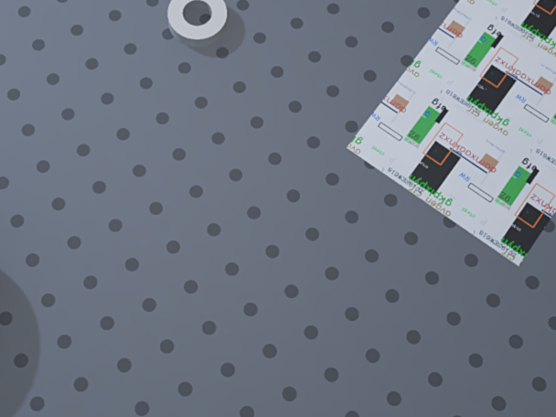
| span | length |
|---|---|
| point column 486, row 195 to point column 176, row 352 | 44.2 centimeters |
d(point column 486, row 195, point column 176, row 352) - 44.2 centimeters.
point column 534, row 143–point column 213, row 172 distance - 42.2 centimeters.
